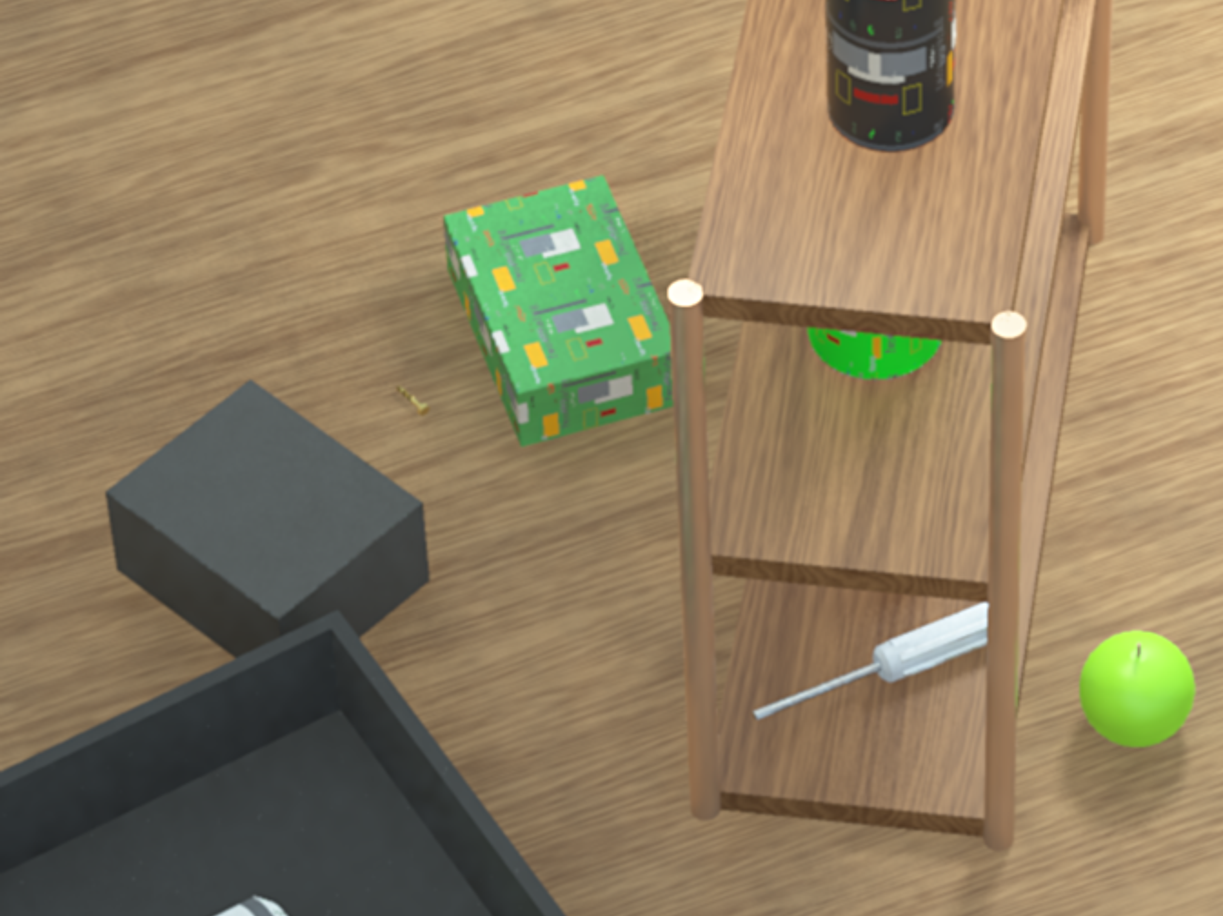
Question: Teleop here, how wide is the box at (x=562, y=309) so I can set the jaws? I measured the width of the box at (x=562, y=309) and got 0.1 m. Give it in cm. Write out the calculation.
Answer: Actual size ≈ 10.0 cm, as given
No estimate is needed, so the answer is 10.0 cm.
